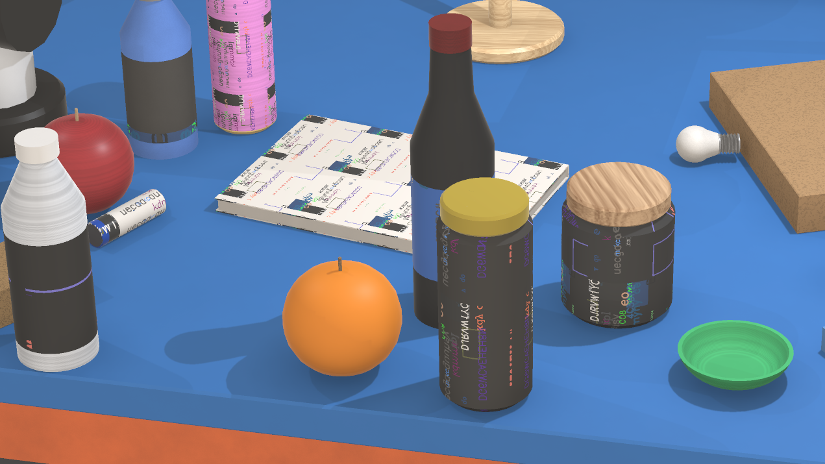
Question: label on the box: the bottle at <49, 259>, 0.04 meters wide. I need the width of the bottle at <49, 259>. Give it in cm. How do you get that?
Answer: Real size = 4.0 cm, as given
Answer: 4.0 cm
